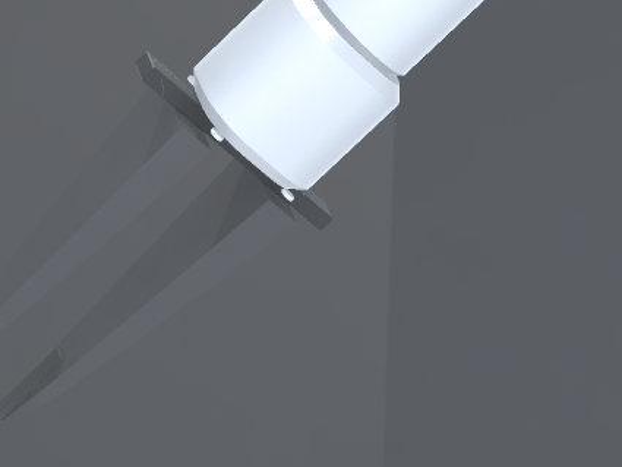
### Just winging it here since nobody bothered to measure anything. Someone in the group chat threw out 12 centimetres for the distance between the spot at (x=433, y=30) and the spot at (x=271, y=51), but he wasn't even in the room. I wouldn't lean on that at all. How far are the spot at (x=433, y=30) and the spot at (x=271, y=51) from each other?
5.2 centimetres

